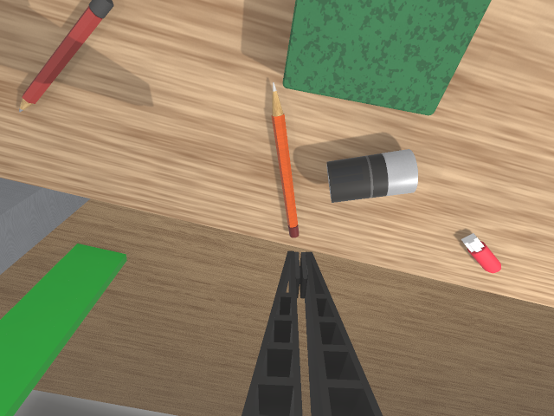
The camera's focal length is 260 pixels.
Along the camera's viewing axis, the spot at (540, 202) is 0.222 m out.
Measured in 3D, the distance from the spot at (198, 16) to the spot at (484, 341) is 2.547 m.
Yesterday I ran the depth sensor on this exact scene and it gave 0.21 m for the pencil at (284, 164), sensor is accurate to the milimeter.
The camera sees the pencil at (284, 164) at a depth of 0.21 m.
